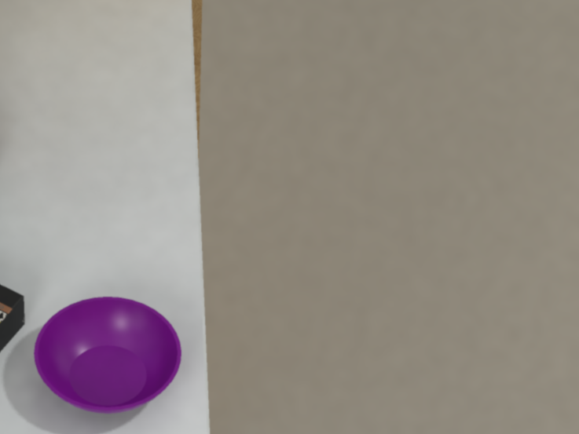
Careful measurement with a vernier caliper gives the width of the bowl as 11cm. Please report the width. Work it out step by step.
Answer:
True size = 11.0 cm (as stated)
No estimate is needed, so the answer is 11.0 cm.
